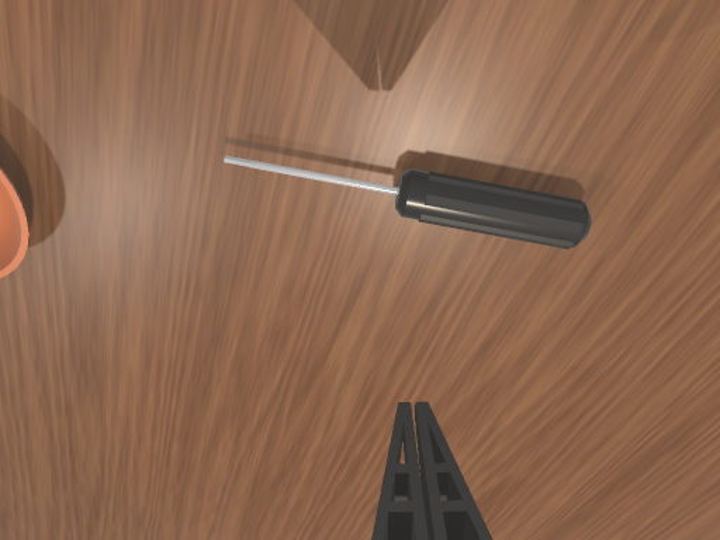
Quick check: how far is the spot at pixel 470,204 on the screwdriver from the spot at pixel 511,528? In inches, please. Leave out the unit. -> 11.1
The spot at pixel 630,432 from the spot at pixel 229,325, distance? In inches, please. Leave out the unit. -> 9.5
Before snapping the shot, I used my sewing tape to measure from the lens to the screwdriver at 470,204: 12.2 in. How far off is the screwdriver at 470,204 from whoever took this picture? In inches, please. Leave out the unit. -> 12.2
